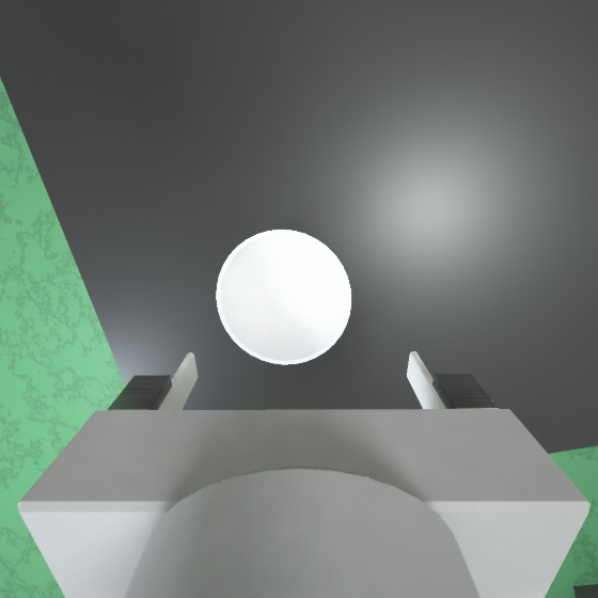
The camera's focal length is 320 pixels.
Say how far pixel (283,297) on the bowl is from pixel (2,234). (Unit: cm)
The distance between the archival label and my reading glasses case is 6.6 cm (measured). 120.5
